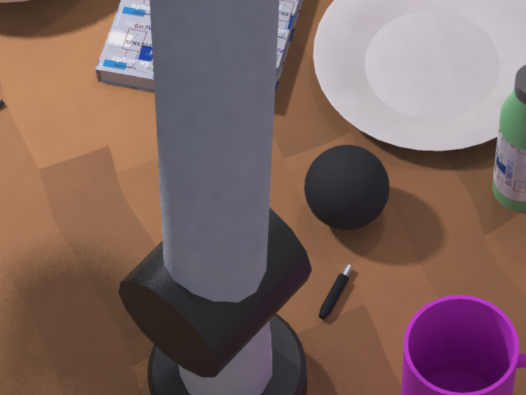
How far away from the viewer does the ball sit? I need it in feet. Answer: It's 4.7 feet away.
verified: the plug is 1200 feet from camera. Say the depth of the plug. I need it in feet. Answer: Roughly 4.7 feet. The 1200 feet figure must have the wrong number or unit.
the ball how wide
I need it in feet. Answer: I'd say 0.2 feet.
